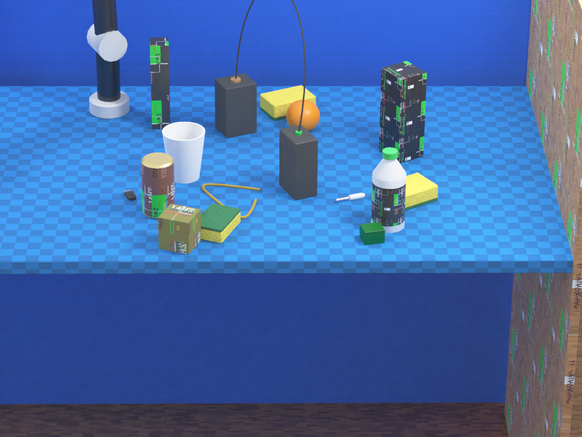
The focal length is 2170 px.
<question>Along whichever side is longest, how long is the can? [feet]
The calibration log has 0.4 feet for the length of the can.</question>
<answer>0.4 feet.</answer>
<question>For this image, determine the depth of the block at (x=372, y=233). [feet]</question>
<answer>13.4 feet.</answer>
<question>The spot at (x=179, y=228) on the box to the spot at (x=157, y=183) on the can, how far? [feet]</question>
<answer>0.5 feet.</answer>
